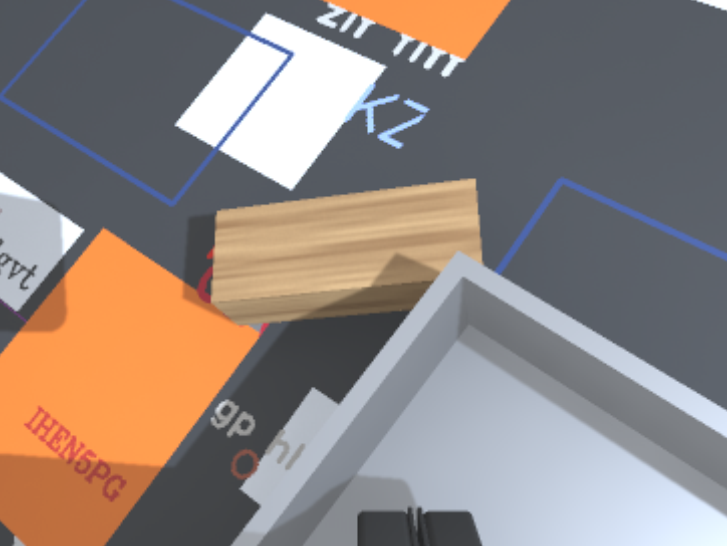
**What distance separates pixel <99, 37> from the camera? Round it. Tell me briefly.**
Around 20cm.

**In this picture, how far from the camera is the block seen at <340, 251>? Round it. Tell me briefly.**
Roughly 13cm.

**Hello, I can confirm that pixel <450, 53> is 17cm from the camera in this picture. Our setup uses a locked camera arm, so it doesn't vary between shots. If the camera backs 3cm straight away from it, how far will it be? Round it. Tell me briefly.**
It works out to 20cm.

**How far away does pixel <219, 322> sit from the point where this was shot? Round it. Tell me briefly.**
The depth is 15cm.

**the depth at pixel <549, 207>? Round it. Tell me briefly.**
15cm from the camera.

